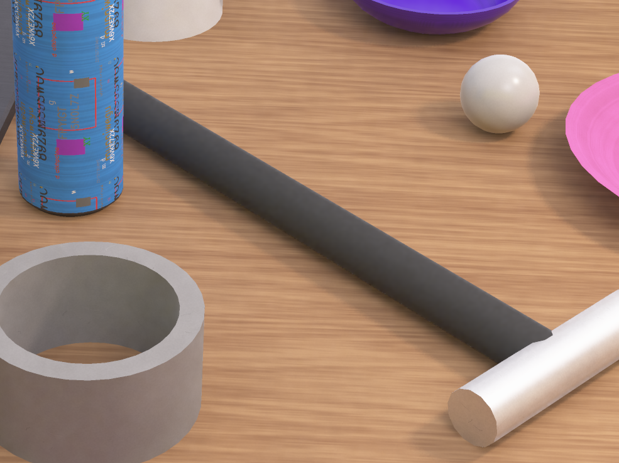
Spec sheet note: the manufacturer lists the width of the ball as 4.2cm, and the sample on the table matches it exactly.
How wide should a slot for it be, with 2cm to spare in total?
6.2cm.

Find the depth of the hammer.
76.3cm.

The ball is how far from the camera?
88.6cm.

